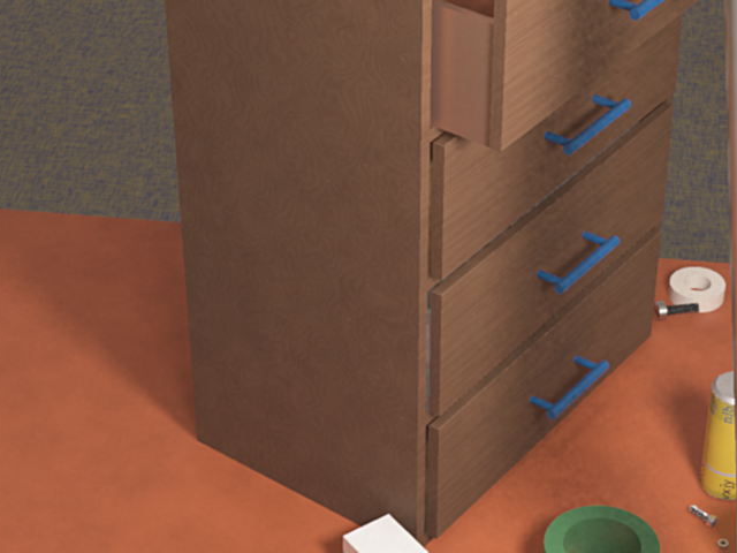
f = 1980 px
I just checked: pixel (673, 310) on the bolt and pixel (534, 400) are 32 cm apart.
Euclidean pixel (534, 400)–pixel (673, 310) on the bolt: 32 cm.
